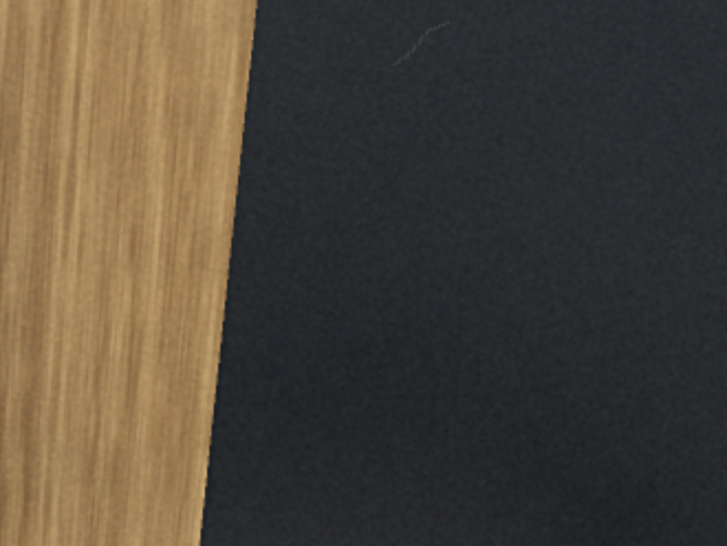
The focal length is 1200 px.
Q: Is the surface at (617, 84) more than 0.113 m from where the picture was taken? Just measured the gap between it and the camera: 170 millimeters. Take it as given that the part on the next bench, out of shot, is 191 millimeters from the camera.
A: yes
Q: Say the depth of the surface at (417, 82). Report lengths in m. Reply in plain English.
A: 0.168 m.
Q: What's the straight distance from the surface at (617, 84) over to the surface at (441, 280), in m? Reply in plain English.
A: It comes to 0.037 m.
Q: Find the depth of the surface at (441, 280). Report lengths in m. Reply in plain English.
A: 0.175 m from the camera.
